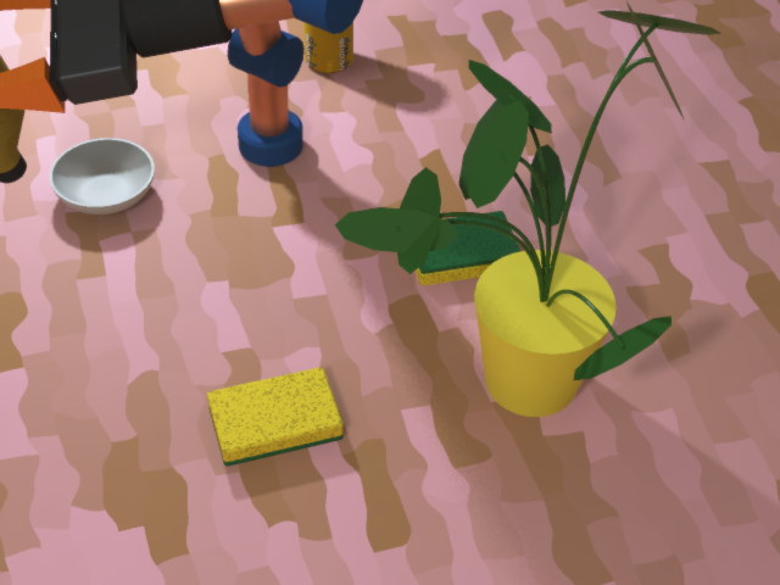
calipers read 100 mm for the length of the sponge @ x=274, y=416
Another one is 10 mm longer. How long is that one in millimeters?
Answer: It works out to 110 mm.
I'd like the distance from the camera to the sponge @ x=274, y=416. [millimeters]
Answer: 1031 mm.
